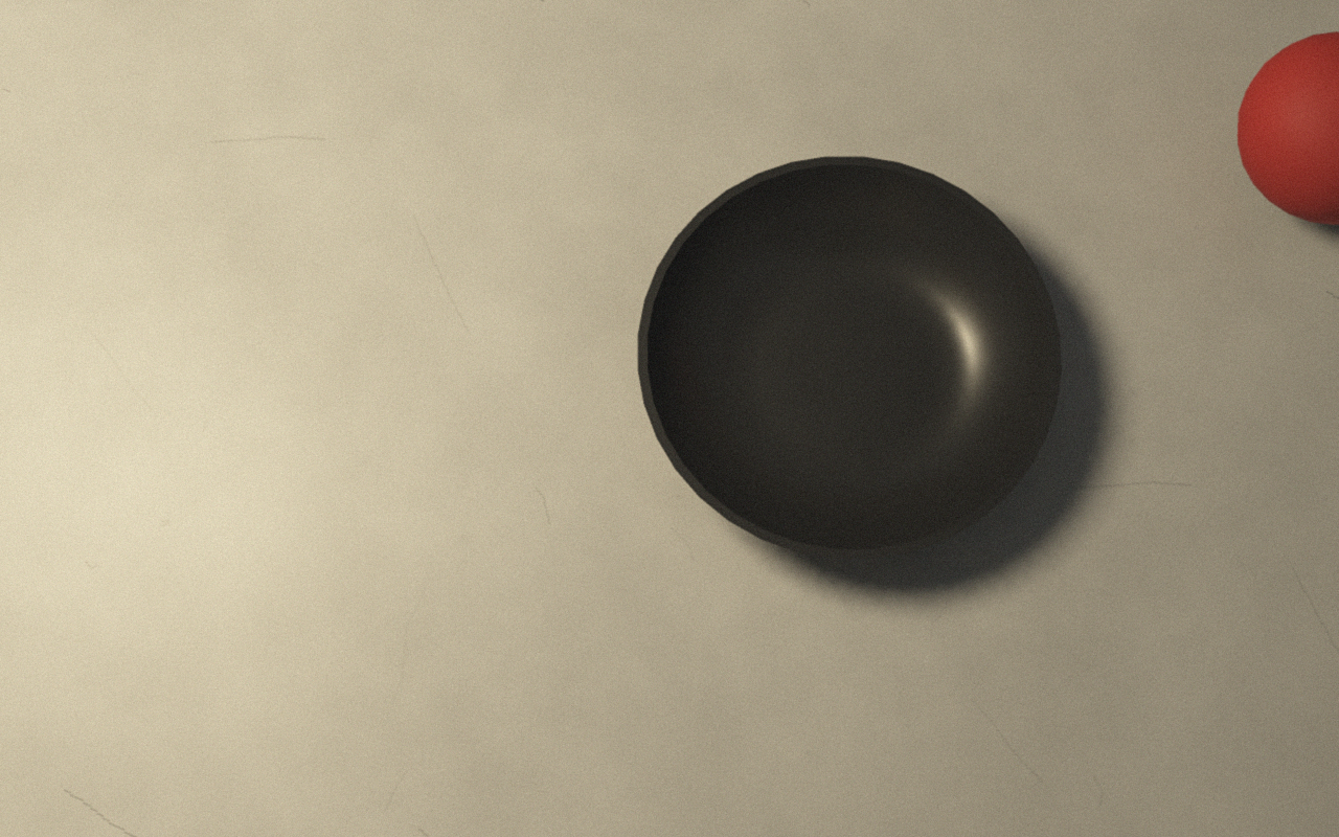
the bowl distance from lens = 69 cm
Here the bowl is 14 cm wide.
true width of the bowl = 14 cm
